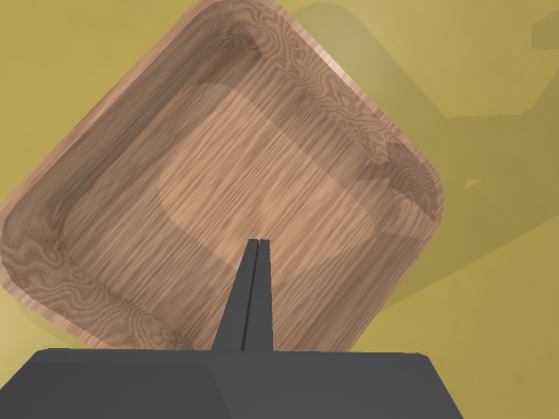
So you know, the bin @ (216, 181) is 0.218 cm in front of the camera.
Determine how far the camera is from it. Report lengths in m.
Roughly 0.218 m. The 0.218 cm figure must have the wrong number or unit.
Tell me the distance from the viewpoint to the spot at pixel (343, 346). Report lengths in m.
0.191 m.
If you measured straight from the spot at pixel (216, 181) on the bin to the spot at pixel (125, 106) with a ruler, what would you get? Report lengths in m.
0.087 m.
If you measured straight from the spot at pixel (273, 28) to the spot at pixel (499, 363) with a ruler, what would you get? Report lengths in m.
0.46 m.
